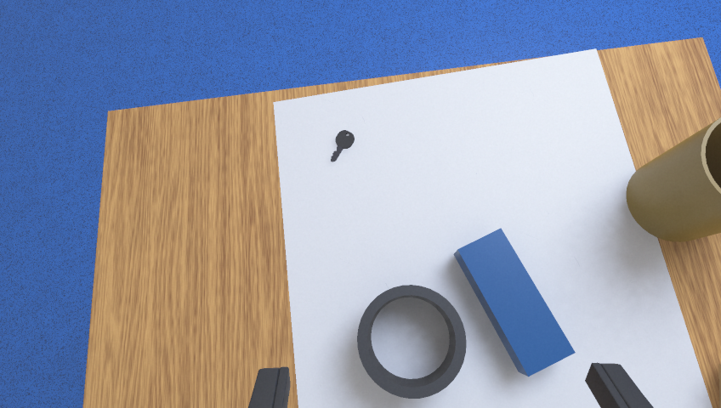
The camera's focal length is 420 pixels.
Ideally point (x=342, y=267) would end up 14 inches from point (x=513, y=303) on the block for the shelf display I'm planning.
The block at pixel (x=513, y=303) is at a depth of 15 inches.
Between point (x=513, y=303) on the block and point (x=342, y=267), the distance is 7 inches.
